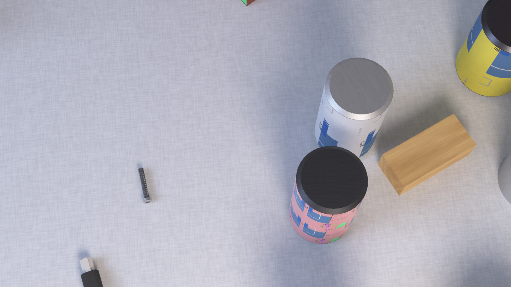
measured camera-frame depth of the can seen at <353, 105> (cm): 73.2
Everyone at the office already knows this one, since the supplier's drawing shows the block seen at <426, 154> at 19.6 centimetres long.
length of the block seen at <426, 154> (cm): 19.6
